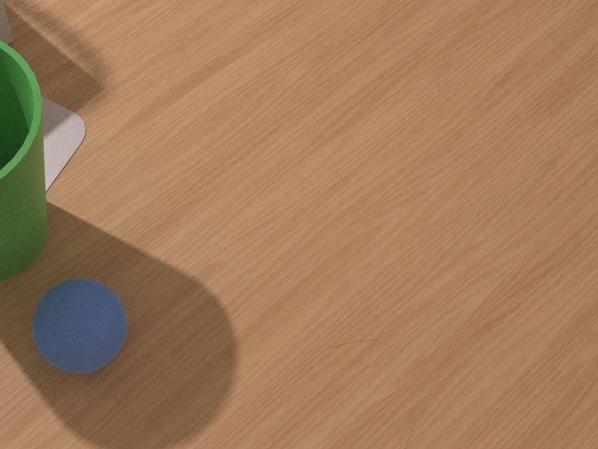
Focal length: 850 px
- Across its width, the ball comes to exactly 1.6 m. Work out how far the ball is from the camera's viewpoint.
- Approximately 14.4in.
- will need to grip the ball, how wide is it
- That 1.6 m doesn't fit this picture. I'd estimate 1.6in.
